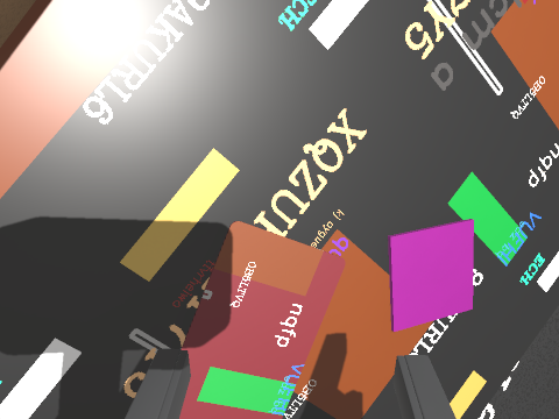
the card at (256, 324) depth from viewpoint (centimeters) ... 17.7
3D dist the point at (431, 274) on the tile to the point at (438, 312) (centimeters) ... 2.1
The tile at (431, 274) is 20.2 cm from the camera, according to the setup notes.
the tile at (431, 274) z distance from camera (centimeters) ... 20.2
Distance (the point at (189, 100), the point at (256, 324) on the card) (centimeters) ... 9.1
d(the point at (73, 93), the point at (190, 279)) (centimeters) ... 7.6
